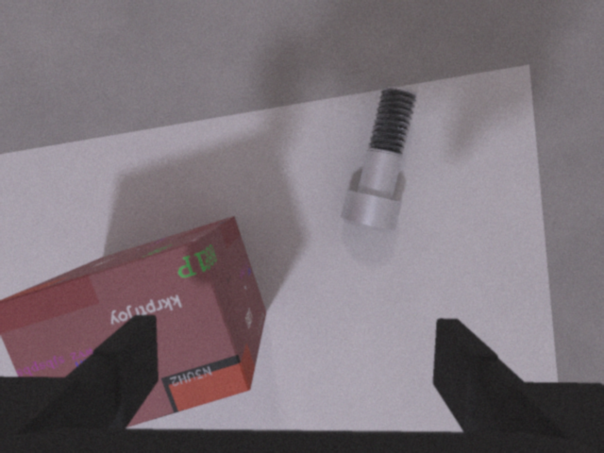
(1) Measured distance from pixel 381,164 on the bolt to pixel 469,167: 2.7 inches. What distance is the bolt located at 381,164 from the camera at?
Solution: 9.1 inches
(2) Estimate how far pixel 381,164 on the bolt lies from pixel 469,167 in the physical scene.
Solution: 2.7 inches
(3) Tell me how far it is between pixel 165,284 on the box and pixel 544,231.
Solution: 9.4 inches
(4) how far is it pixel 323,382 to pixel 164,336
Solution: 5.7 inches
